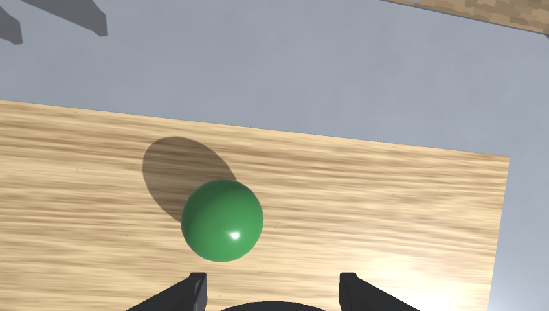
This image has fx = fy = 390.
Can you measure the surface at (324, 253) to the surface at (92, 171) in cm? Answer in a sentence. The surface at (324, 253) and the surface at (92, 171) are 18.8 cm apart.
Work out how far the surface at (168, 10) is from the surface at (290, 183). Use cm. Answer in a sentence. The 3D distance between the surface at (168, 10) and the surface at (290, 183) comes to 15.7 cm.
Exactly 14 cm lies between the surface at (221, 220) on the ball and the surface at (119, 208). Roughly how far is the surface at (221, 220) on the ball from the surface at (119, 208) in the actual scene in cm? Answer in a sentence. As the crow flies, the surface at (221, 220) on the ball to the surface at (119, 208) is 14 cm.
